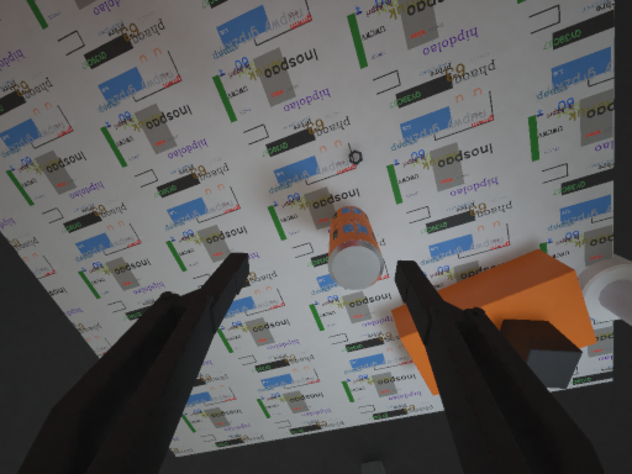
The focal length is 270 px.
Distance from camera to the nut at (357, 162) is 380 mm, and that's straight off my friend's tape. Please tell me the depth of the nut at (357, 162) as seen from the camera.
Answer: 380 mm
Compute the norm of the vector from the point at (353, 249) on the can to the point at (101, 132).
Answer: approximately 404 mm
